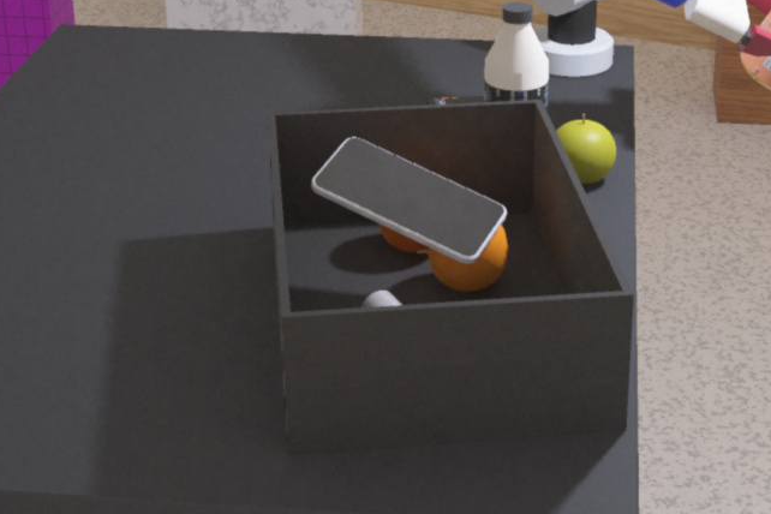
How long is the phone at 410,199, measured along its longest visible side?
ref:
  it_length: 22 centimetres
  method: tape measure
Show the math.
Real size = 22.0 cm (your figure)
There's nothing to calculate: the length is 22.0 cm.
